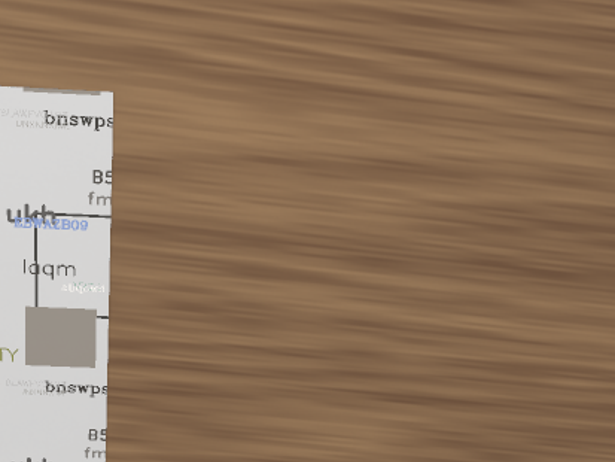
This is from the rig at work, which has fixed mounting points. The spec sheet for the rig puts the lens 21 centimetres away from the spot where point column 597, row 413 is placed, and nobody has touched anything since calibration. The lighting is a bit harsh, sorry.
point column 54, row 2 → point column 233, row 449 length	9 centimetres
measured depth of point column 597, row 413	21 centimetres
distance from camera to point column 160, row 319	19 centimetres
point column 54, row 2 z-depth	17 centimetres
